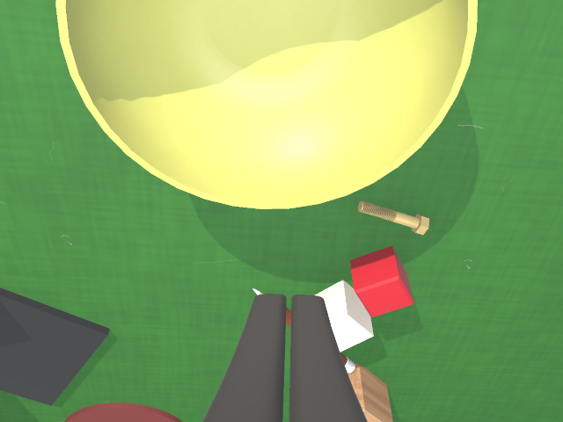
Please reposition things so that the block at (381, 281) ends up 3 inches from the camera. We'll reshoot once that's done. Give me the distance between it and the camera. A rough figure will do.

about 11 inches

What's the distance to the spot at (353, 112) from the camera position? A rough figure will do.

about 9 inches

